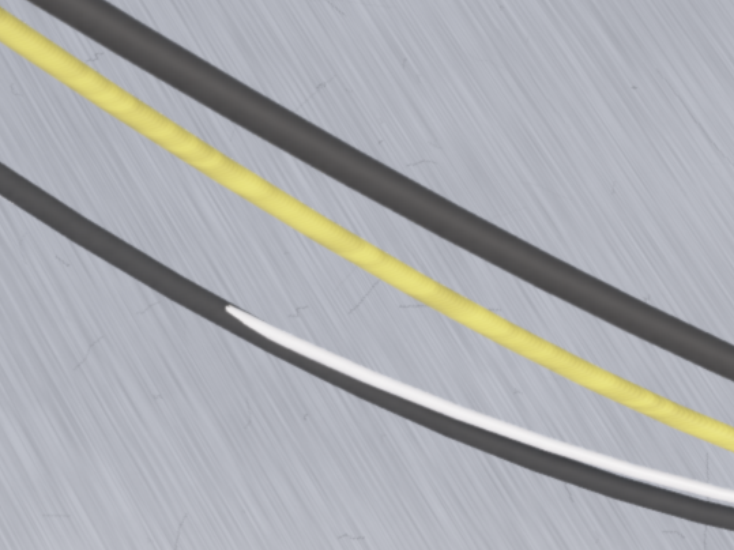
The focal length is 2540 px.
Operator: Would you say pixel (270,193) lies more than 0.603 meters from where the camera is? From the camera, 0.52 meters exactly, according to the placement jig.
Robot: No.
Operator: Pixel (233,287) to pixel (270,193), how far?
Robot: 0.28 meters.
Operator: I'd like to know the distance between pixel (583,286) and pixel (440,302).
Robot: 0.032 meters.
